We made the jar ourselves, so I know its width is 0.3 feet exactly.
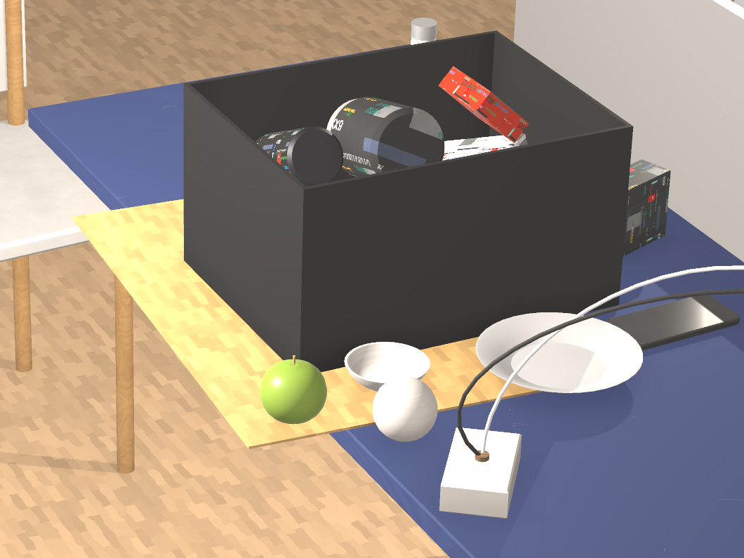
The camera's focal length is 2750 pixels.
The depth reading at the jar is 7.8 feet.
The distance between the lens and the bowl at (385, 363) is 7.9 feet.
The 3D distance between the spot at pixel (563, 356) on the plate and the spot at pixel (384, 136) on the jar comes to 0.8 feet.
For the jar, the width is 0.3 feet.
